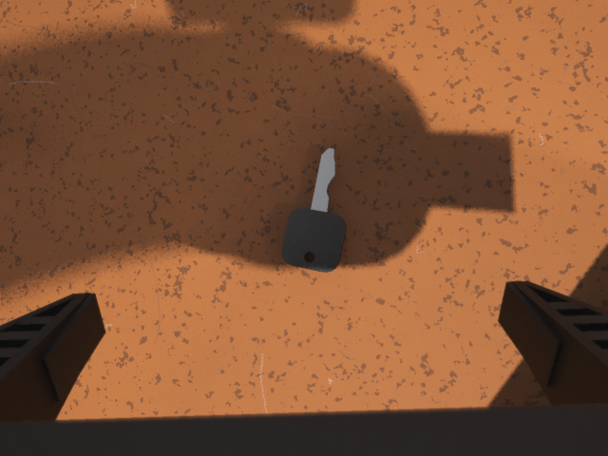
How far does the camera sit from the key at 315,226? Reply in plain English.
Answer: The distance between the lens and the key at 315,226 is 15.6 cm.
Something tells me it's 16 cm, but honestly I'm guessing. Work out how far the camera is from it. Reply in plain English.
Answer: Along the camera's viewing axis, the key at 315,226 is 15.6 cm out.
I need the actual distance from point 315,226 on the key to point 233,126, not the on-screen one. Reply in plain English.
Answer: Measured point to point, point 315,226 on the key and point 233,126 are 5.3 cm apart.
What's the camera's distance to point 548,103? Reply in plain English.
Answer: Seen from the camera, point 548,103 lies at a depth of 14.6 cm.
